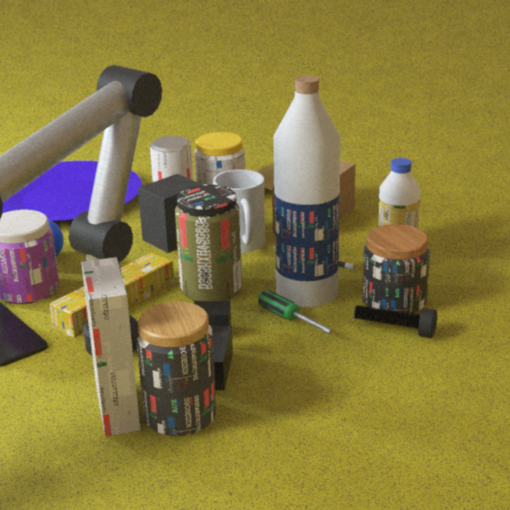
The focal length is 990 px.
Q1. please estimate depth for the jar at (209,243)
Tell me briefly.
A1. 1.33 m.

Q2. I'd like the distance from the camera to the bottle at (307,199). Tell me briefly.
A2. That's 1.3 m.

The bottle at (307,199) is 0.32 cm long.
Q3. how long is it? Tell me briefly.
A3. About 0.32 m, going by the photo. Is 0.32 cm a typo?

